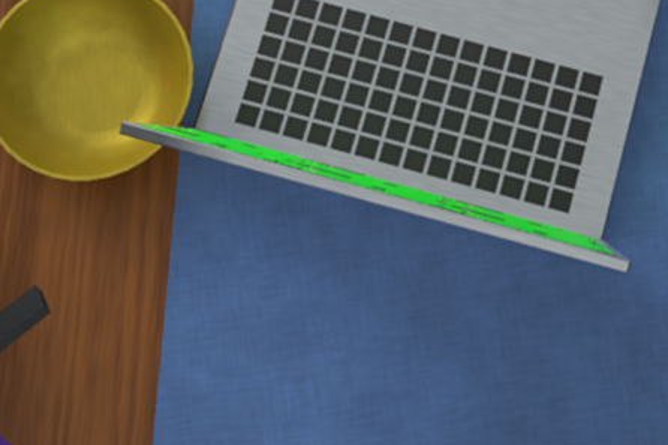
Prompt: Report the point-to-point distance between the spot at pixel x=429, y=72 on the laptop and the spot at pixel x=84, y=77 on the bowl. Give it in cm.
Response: 26.8cm.

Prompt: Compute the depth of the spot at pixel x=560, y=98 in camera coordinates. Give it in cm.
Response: 100.9cm.

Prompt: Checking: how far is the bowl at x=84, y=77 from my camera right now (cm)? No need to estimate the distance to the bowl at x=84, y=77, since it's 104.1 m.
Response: That 104.1 m doesn't fit this picture. I'd estimate 104.1cm.

